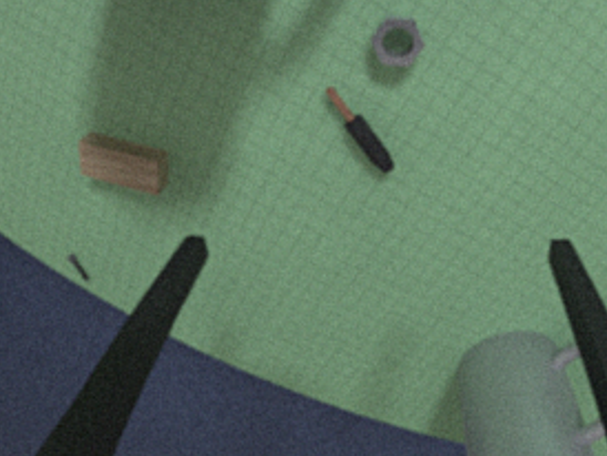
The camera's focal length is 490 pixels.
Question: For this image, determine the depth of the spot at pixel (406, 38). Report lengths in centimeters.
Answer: About 18.9 cm.

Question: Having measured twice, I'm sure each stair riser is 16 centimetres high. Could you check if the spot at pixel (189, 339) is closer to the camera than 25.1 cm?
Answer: No.

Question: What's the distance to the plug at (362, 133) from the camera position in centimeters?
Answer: About 20.7 cm.

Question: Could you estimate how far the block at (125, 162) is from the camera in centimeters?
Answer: About 23.5 cm.

